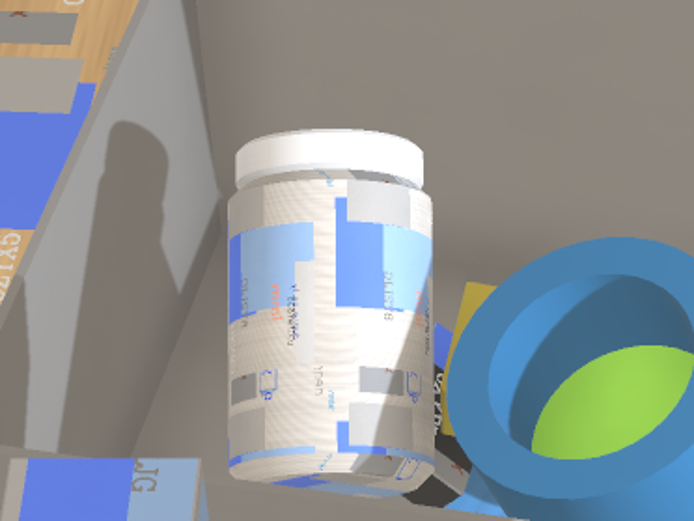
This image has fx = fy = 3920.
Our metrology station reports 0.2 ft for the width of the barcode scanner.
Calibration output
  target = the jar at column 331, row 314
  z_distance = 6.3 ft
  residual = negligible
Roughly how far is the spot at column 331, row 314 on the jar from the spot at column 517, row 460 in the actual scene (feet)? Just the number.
0.4
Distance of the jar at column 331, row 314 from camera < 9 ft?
Yes
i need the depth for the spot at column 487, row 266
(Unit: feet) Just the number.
7.3
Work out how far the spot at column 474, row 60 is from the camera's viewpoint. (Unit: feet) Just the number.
7
